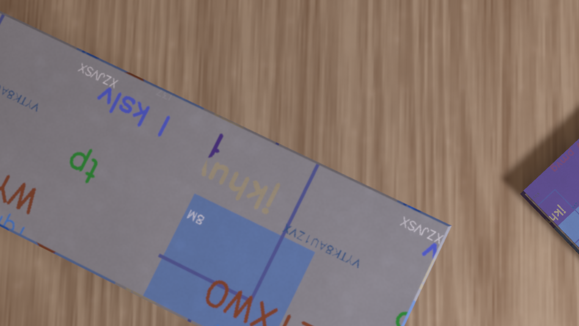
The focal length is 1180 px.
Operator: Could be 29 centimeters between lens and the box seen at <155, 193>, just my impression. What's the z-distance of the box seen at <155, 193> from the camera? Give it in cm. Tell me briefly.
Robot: The z-distance from the camera to the box seen at <155, 193> is 36.5 centimeters.
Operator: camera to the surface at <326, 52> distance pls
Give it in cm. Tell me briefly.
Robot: The distance from the camera to the surface at <326, 52> is 67.9 centimeters.
